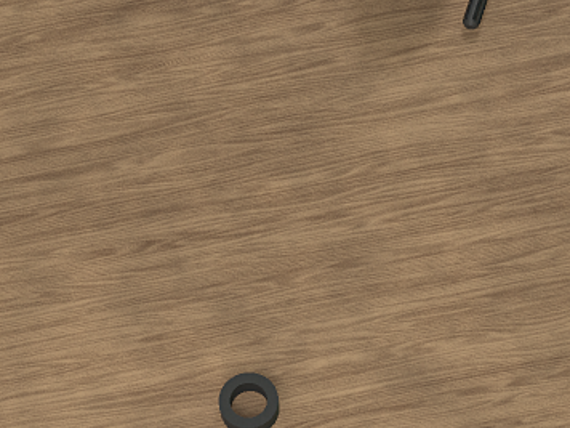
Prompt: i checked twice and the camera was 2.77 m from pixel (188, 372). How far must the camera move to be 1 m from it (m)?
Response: 1.77 m

